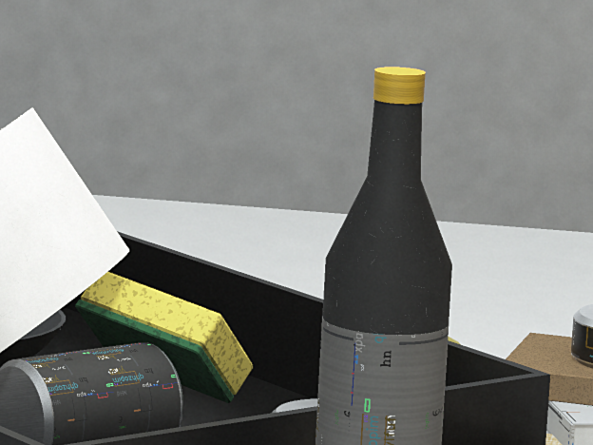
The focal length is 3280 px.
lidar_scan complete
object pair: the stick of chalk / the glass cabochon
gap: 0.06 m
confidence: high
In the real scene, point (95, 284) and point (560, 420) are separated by 0.34 m, point to point.
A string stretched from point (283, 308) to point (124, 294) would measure 0.21 m.
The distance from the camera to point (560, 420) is 2.29 m.
